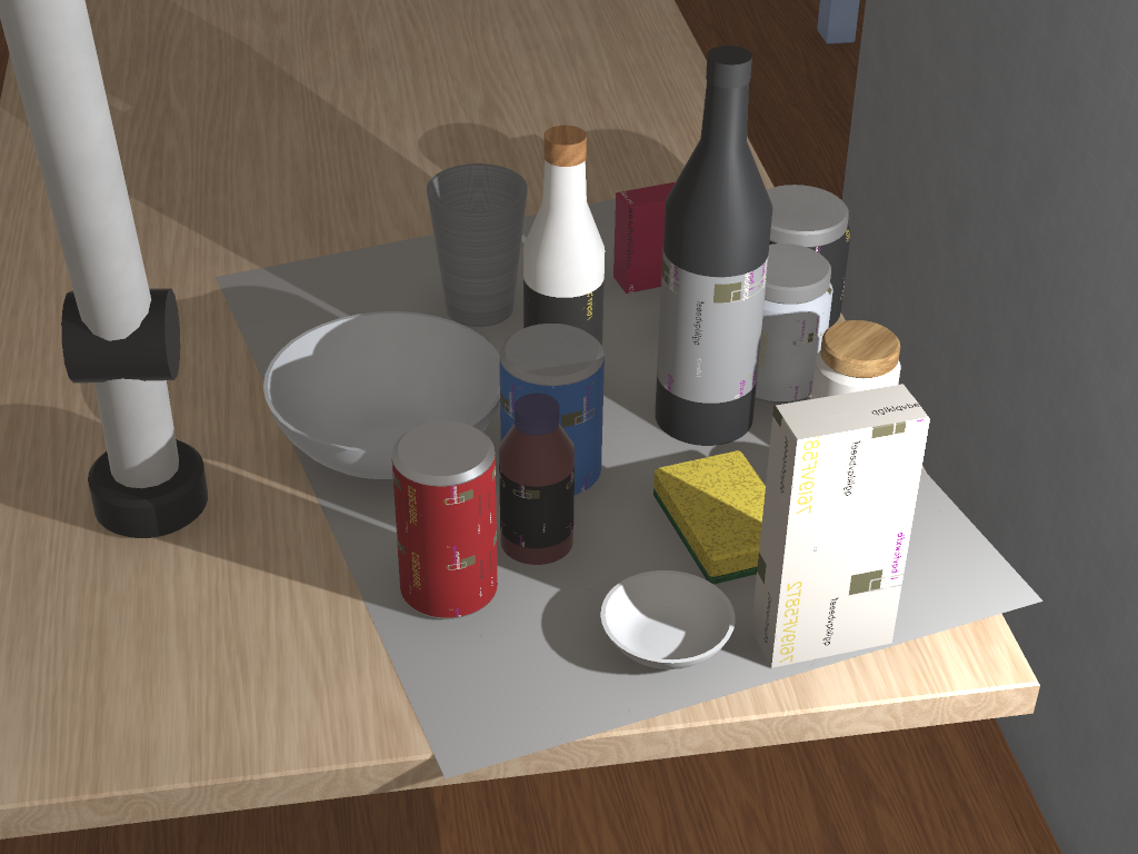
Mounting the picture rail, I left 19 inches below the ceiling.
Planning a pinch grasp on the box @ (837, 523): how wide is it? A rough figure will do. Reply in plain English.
The physical width of the box @ (837, 523) comes out to 4 inches.
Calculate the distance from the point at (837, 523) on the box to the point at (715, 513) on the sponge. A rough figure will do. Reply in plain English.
Straight-line distance, the point at (837, 523) on the box to the point at (715, 513) on the sponge: 6 inches.
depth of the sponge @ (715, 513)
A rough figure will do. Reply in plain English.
Seen from the camera, the sponge @ (715, 513) lies at a depth of 48 inches.
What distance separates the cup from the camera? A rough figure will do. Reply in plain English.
In camera coordinates, the cup has a depth of 54 inches.
